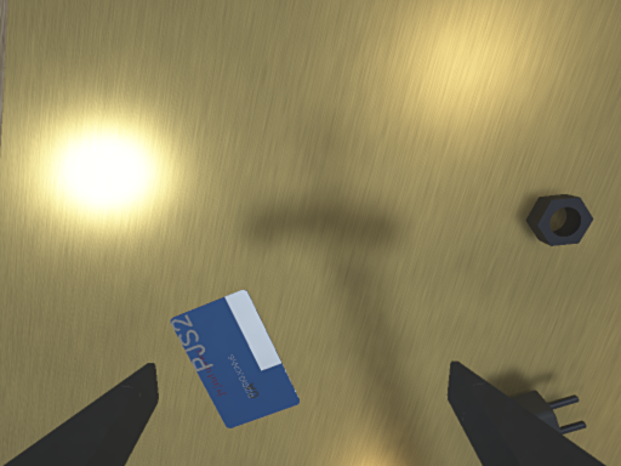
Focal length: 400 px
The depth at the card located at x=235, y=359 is 10.2 inches.
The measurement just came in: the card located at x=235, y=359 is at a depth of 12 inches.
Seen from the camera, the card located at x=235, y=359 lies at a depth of 12 inches.
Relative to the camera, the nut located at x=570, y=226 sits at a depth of 10.5 inches.
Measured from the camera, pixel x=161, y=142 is 10.7 inches away.
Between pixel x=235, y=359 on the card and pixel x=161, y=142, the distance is 6.5 inches.
